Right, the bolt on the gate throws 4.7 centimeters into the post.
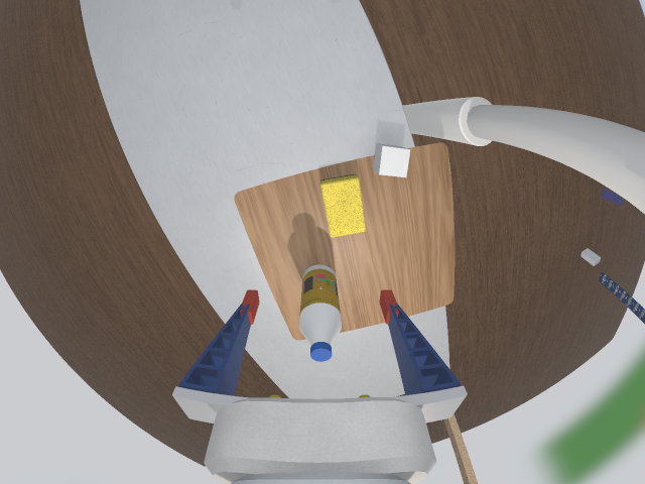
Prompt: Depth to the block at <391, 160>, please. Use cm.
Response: The depth is 37.3cm.

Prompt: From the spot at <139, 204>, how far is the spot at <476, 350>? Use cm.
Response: About 299.6cm, straight-line.

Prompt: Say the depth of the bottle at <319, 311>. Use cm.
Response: Roughly 38cm.

